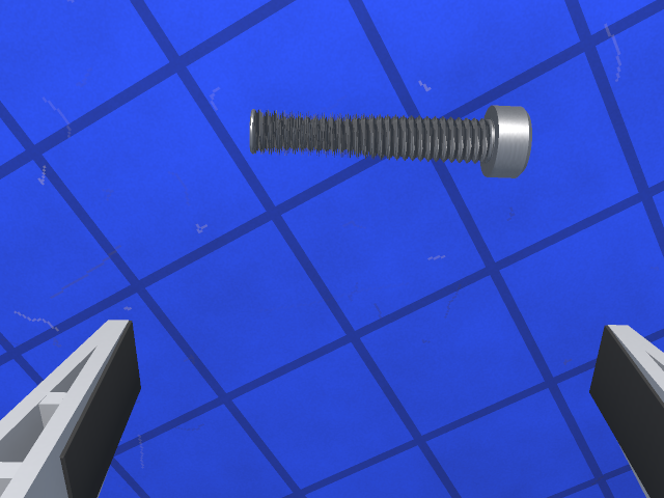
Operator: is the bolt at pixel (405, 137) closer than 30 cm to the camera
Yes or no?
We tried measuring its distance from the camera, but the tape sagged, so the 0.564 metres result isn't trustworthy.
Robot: Yes.
